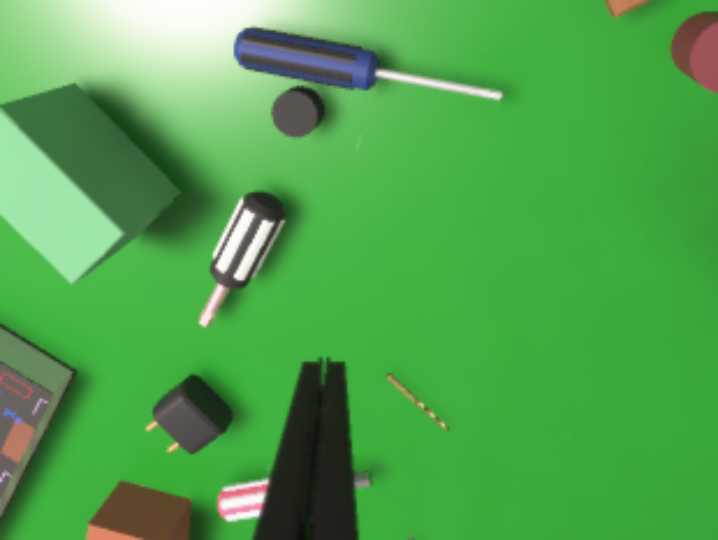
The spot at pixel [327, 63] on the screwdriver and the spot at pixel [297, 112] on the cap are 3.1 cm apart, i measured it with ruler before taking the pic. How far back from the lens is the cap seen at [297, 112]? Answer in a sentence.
The distance from the camera to the cap seen at [297, 112] is 34 cm.

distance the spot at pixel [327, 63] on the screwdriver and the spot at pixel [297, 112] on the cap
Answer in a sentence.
As the crow flies, the spot at pixel [327, 63] on the screwdriver to the spot at pixel [297, 112] on the cap is 3.1 cm.

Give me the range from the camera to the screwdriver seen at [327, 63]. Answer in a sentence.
Seen from the camera, the screwdriver seen at [327, 63] lies at a depth of 32.2 cm.

